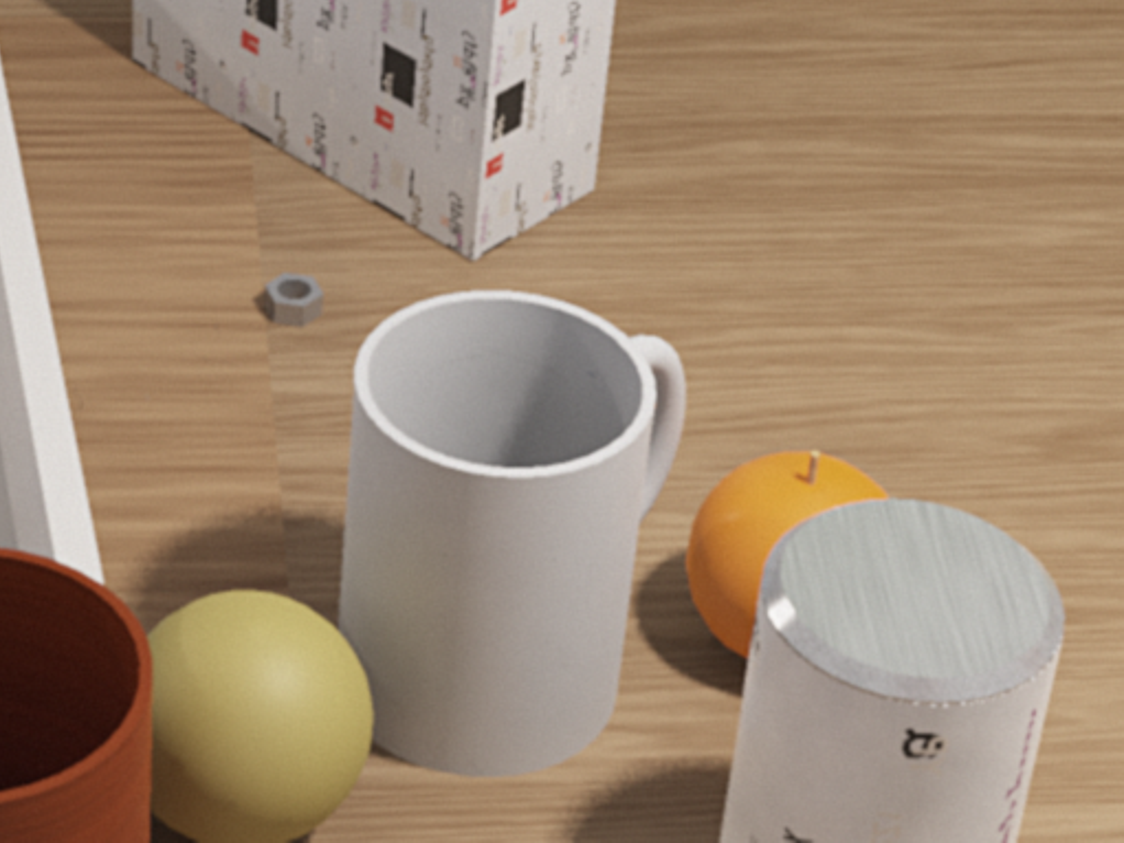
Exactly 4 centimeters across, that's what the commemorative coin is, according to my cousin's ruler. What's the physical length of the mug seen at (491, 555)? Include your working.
Distance from the camera ≈ 96.2 cm
Opposite edges: (428, 766), (543, 297)
Apparent size = √((543 − 428)² + (766 − 297)²) = 483 px
Focal length ≈ 3570 px
True size = distance from the camera × apparent size ÷ focal length = 96.2 × 483 ÷ 3570 = 13.0 cm
